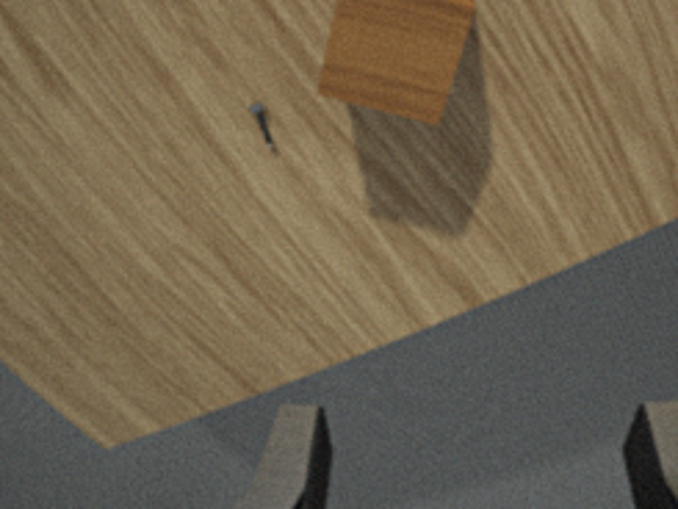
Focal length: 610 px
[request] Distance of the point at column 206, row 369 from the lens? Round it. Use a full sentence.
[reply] The z-distance from the camera to the point at column 206, row 369 is 21 inches.
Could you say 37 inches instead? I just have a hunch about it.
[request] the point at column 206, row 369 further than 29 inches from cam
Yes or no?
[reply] no
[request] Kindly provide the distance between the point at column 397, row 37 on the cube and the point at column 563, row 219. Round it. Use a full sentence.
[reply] The 3D distance between the point at column 397, row 37 on the cube and the point at column 563, row 219 comes to 7 inches.
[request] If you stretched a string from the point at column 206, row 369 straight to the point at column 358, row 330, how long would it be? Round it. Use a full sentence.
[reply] The direct distance between the point at column 206, row 369 and the point at column 358, row 330 works out to 6 inches.
